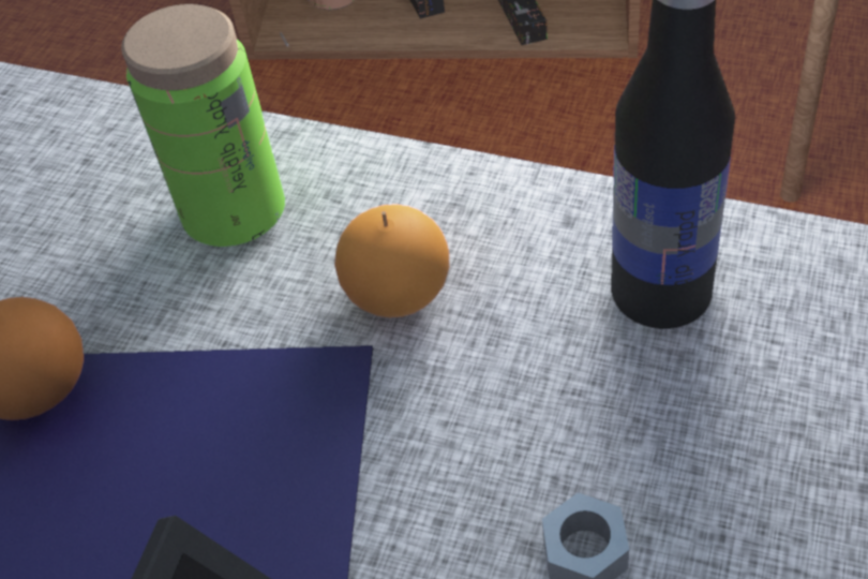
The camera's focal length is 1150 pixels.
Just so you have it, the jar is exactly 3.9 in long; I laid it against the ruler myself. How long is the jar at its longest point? 3.9 in.
